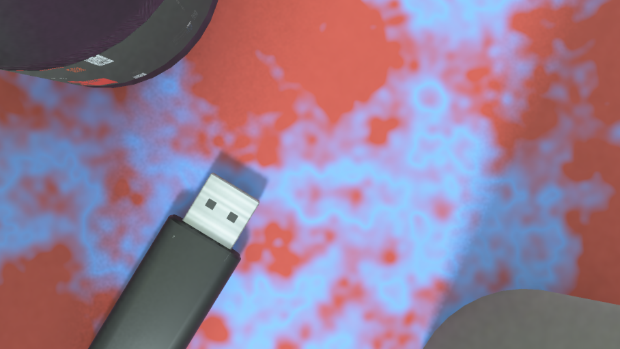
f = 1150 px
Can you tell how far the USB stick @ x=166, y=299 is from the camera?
Around 240 mm
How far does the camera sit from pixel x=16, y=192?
Around 247 mm
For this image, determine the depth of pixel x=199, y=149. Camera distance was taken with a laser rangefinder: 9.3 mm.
9.3 mm can't be right. It looks like about 248 mm.
